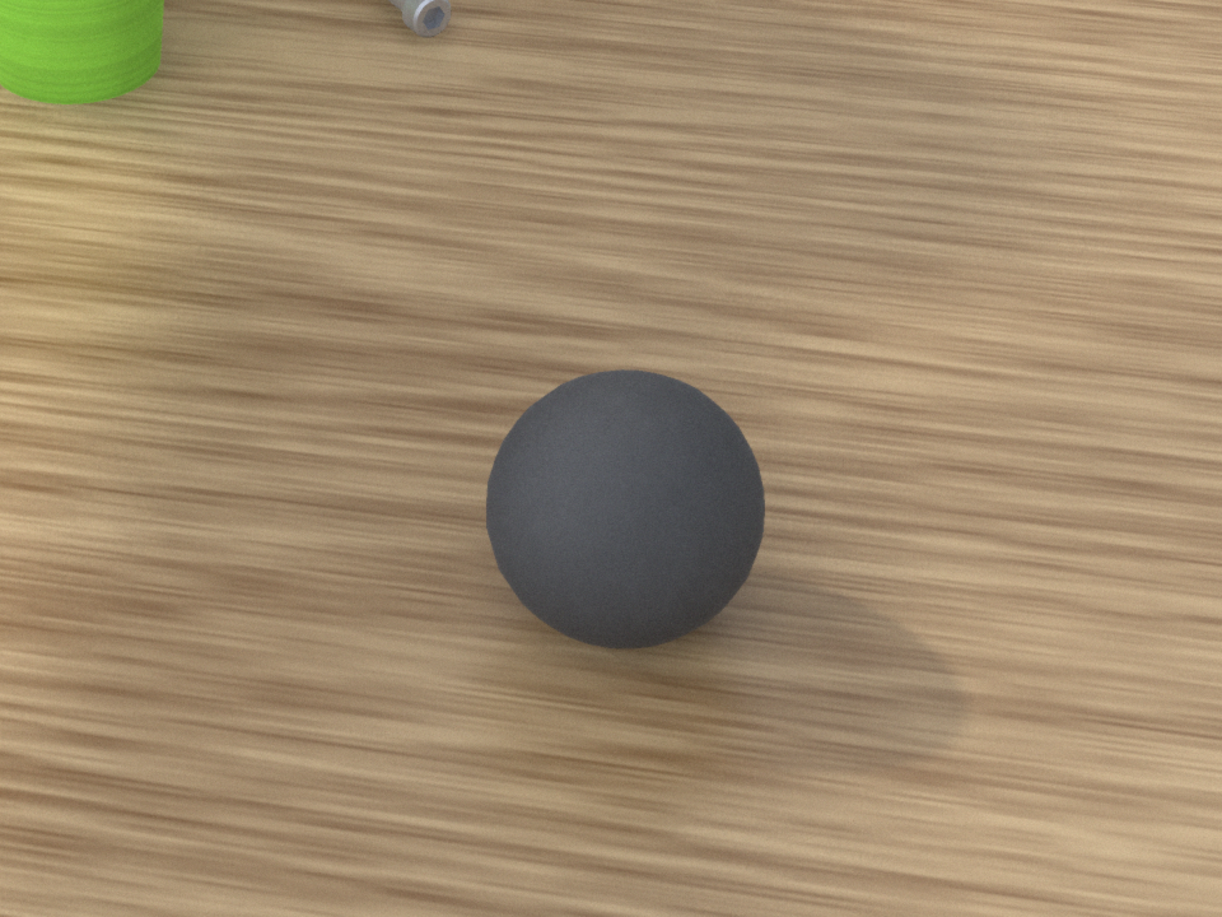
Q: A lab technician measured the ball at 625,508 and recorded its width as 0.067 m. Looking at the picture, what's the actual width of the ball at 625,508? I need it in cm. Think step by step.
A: Physical size ≈ 6.7 cm, as given
No estimate is needed, so the answer is 6.7 cm.
